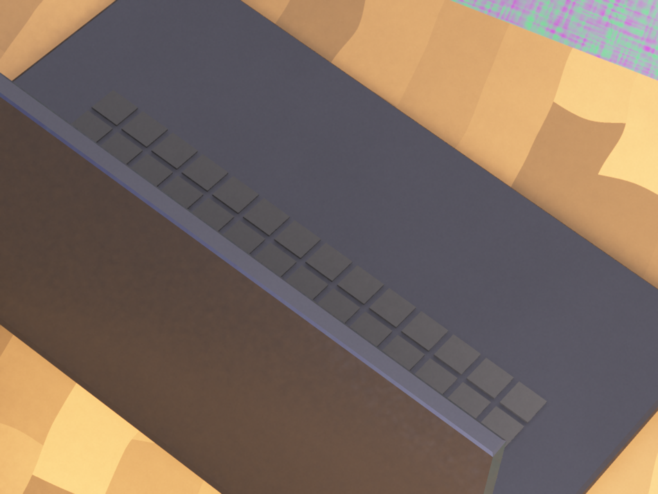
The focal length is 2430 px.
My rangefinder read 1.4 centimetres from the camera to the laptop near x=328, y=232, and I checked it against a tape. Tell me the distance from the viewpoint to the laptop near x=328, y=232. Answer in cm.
I think there's been a mix-up: it looks like 115.7 centimetres, not 1.4 centimetres.

